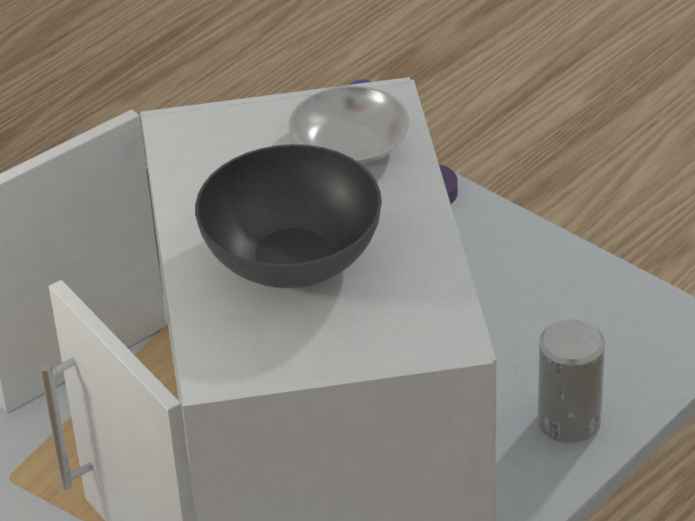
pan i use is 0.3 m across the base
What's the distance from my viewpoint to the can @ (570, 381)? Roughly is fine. Approx. 2.3 m
